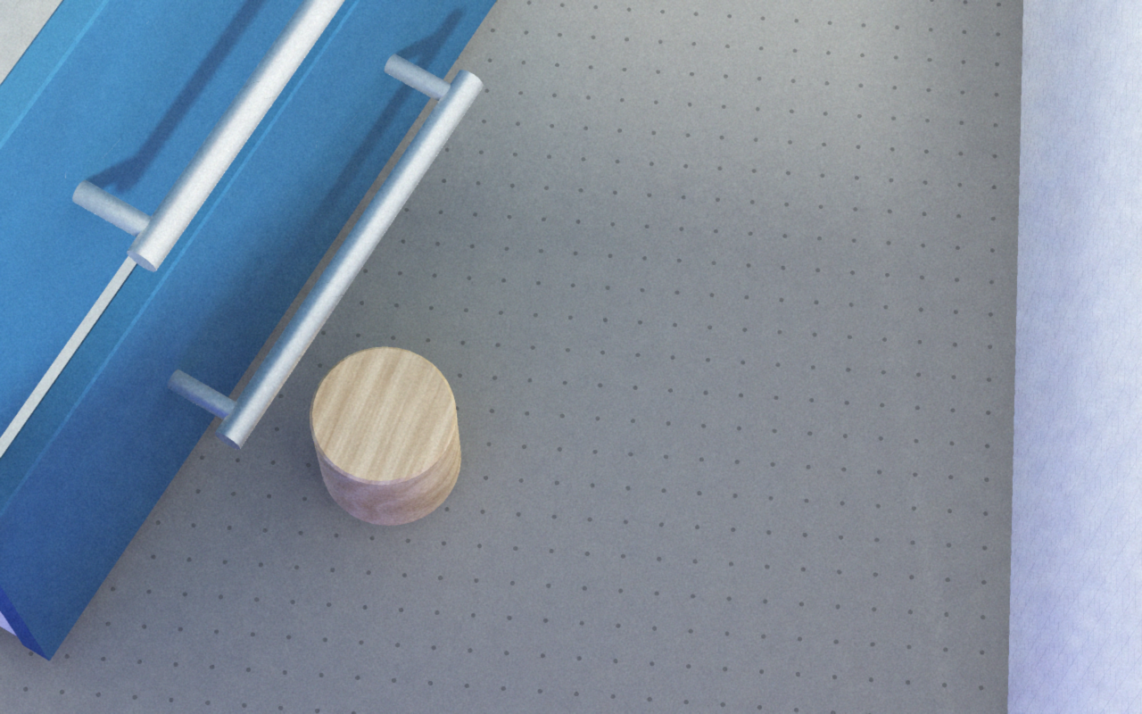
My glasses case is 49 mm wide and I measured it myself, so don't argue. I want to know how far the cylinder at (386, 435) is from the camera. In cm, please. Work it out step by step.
Real size ≈ 5.3 cm
Edges: (317, 453), (456, 418)
Size in the image = √((456 - 317)² + (453 - 418)²) = 143 px
Focal length ≈ 2900 px
Distance from the camera = focal length × real size / size in the image = 2900 × 5.3 / 143 = 107.5 cm
